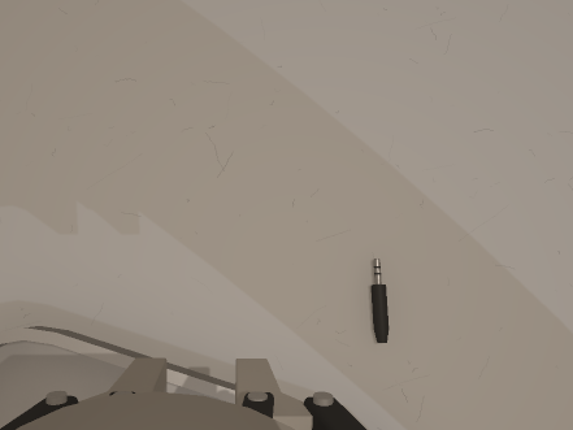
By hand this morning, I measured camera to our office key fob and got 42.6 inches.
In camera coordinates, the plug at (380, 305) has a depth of 10.5 inches.
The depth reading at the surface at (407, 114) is 11.6 inches.
